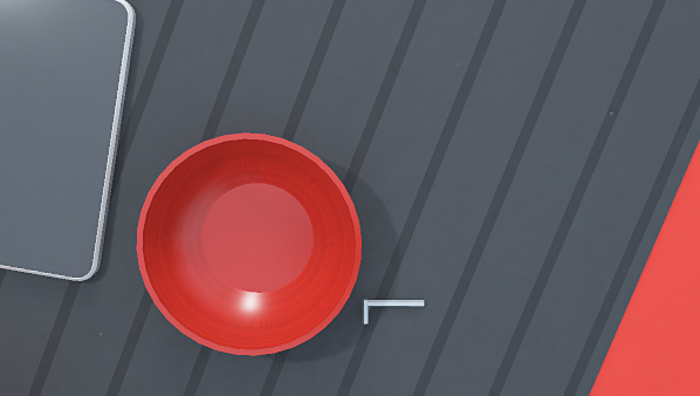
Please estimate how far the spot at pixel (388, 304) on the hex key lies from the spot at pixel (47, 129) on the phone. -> 0.206 m
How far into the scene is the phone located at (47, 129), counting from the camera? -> 0.406 m
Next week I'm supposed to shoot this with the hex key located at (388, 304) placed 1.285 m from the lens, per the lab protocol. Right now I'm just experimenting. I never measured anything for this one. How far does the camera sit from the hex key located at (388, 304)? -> 0.415 m
